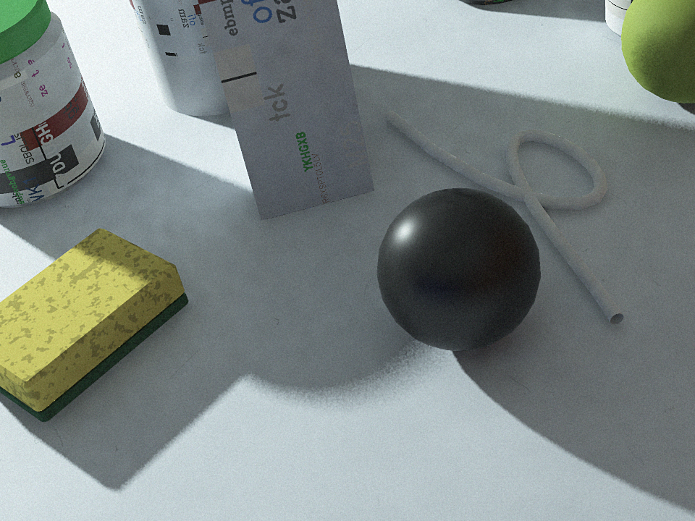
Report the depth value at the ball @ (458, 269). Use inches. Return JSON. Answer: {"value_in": 16.6}
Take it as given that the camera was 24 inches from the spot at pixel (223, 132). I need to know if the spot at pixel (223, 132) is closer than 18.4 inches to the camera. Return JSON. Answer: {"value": false}
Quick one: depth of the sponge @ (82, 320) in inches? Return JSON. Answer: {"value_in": 18.7}
